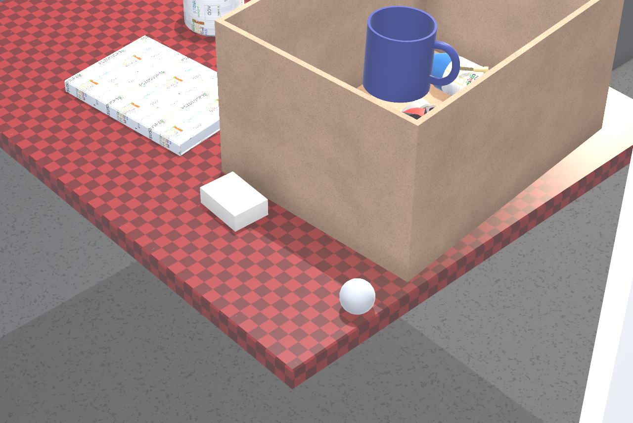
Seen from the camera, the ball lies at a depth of 1.47 m.
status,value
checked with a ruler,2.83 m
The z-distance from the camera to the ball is 2.83 m.
